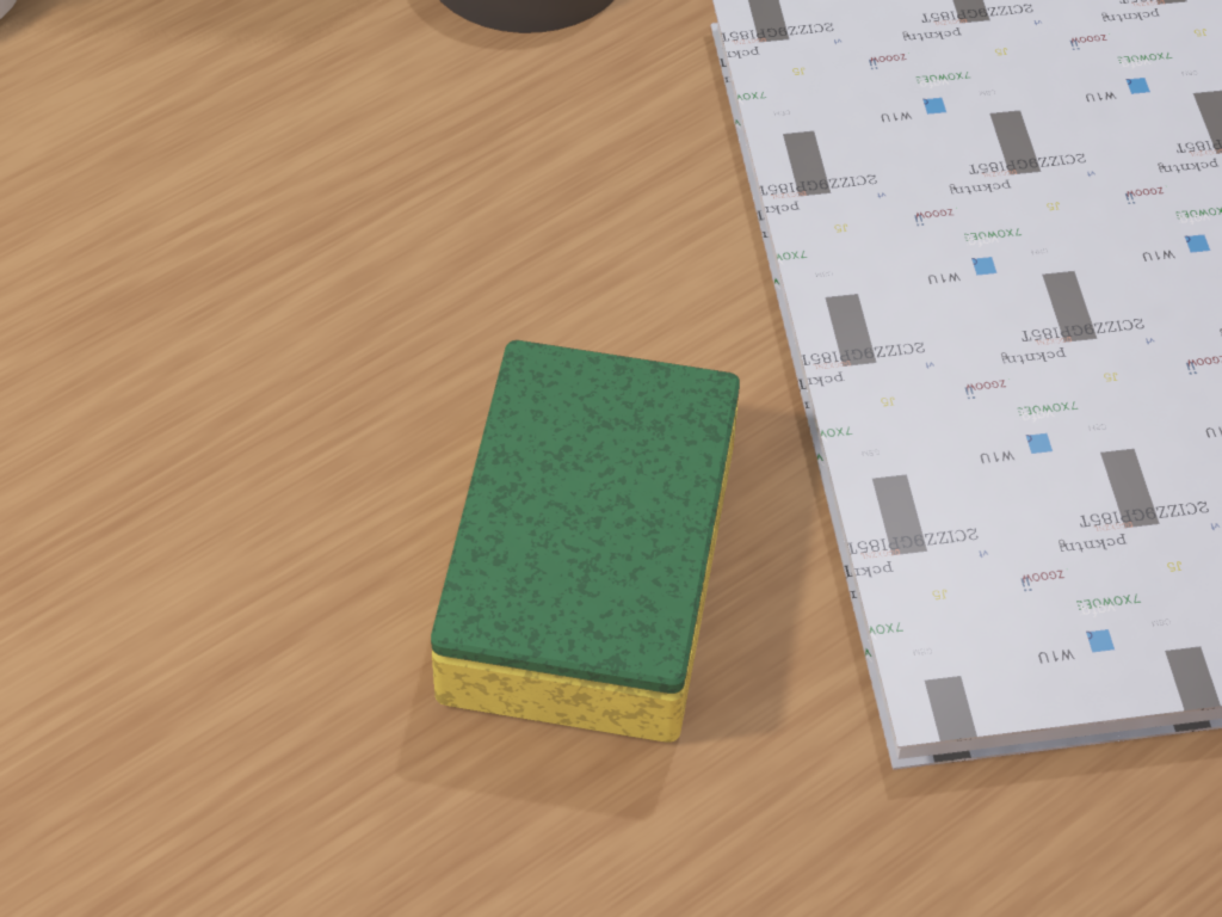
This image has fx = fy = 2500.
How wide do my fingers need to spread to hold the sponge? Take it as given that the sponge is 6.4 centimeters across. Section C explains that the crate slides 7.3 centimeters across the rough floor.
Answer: 6.4 centimeters
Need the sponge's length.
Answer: roughly 10.1 centimeters
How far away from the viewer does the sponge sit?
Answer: roughly 62.8 centimeters
